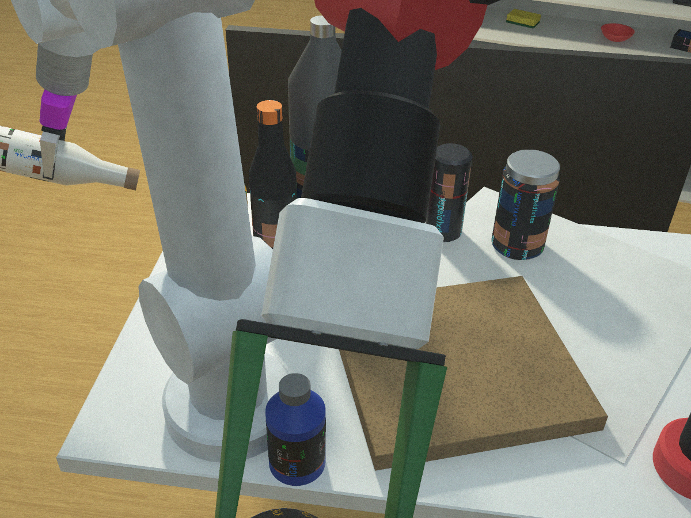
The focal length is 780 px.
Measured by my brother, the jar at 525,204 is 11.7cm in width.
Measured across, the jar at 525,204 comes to 11.7cm.
